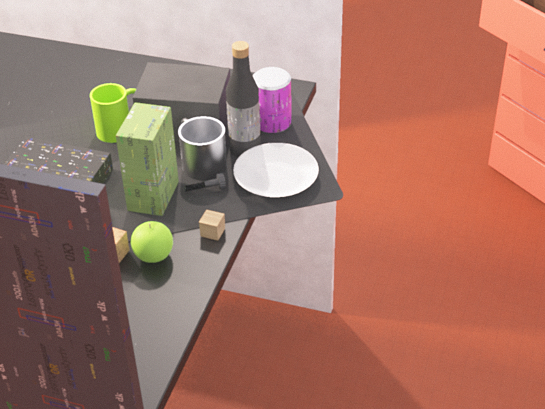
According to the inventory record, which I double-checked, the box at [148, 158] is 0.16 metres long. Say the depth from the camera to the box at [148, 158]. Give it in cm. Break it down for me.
Actual span ~ 16.0 cm (given)
Opposite edges: (141, 103), (153, 214)
Span in pixels = sqrt((153 - 141)**2 + (214 - 103)**2) = 112 px
Focal length ~ 980 px
Depth = focal length * actual span / span in pixels = 980 * 16.0 / 112 = 140.0 cm
